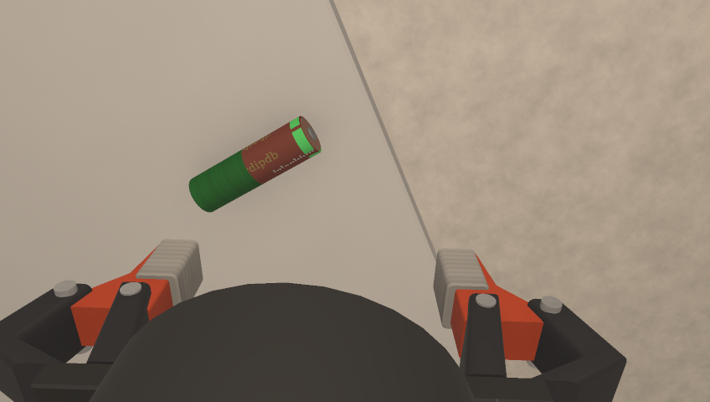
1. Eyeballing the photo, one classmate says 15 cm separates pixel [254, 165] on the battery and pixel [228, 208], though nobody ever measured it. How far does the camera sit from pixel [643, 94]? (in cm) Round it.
106 cm
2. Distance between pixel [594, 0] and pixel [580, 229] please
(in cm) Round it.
55 cm
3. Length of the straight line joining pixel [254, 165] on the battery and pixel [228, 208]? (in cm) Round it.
5 cm
